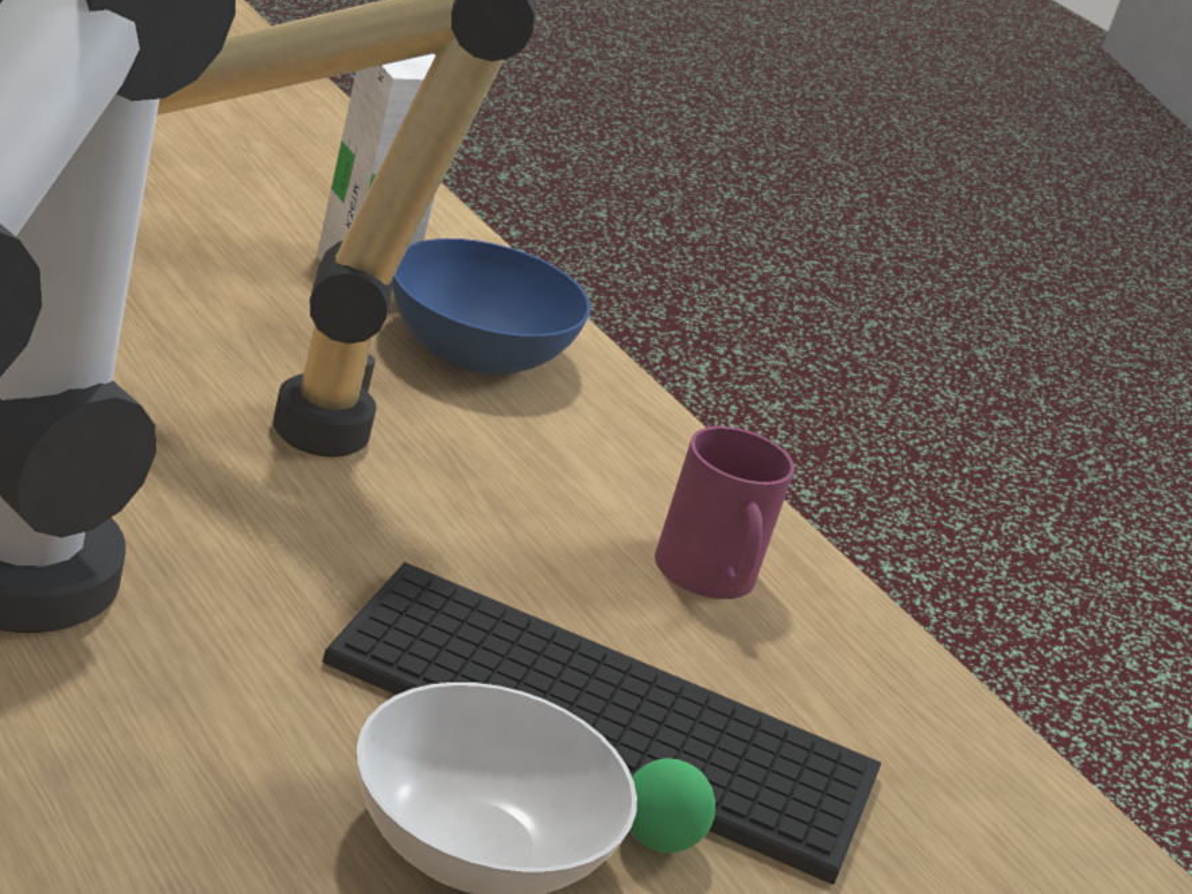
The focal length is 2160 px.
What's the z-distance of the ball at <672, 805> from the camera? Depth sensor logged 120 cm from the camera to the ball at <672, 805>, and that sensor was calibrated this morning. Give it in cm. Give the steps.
Depth = 120.0 cm (your figure)
No estimate is needed, so the answer is 120.0 cm.
